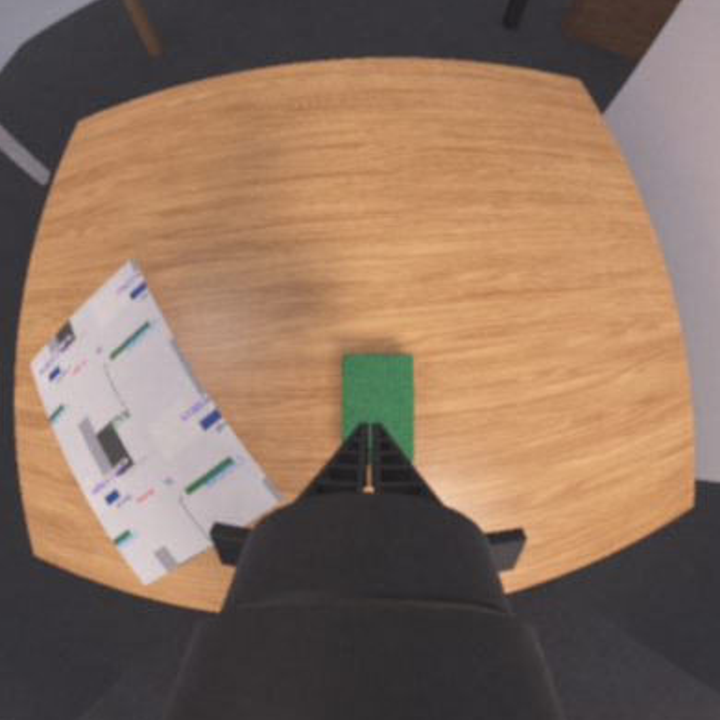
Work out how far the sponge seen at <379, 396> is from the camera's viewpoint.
around 27.1 centimeters
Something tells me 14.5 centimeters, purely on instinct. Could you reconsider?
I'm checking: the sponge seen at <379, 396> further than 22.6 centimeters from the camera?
yes
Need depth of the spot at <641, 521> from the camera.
around 28.4 centimeters
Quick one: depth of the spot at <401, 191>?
around 32.7 centimeters
